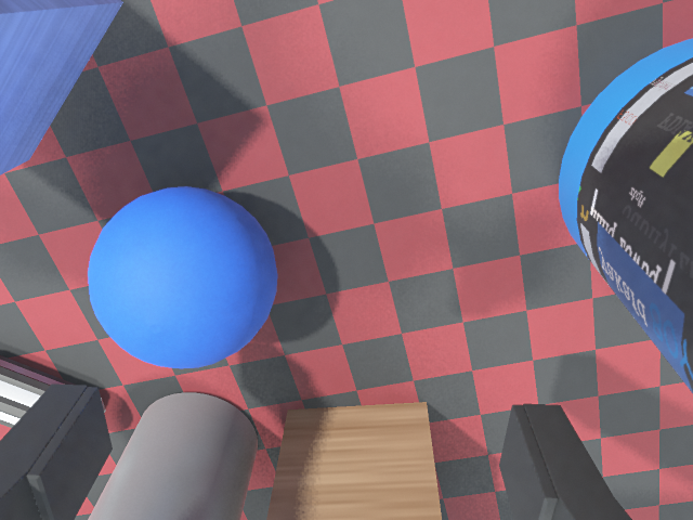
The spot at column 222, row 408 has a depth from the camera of 18.4 centimeters.
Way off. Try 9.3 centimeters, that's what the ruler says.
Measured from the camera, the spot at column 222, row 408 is 9.3 centimeters away.
